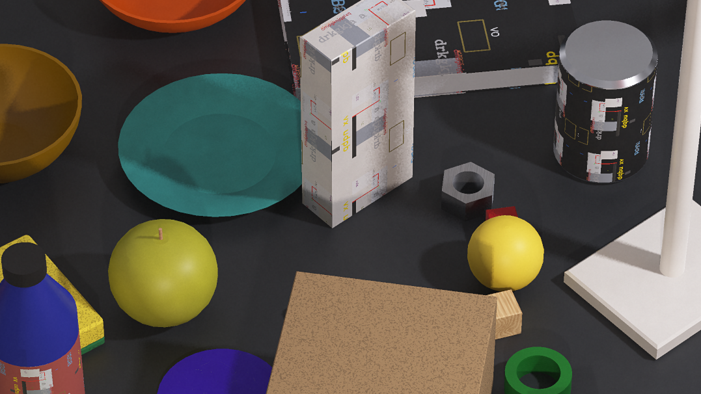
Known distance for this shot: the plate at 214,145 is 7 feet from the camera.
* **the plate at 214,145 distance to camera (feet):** 7
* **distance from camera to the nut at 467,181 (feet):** 7
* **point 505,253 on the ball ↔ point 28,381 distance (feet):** 1
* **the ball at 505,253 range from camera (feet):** 7
